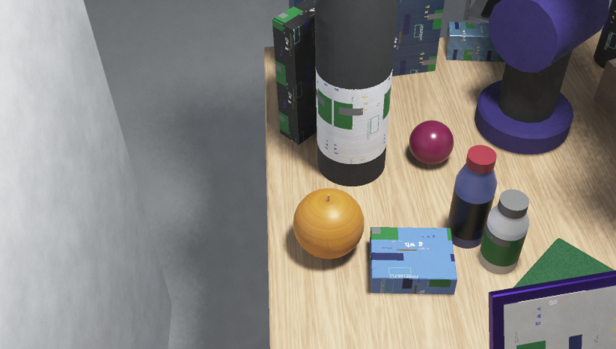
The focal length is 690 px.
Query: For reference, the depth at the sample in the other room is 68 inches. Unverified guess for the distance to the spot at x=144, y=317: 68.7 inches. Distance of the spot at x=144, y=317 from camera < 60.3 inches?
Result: yes
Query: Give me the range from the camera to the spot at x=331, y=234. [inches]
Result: 29 inches
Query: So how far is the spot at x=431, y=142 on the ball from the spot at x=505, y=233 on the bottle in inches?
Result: 6.9 inches
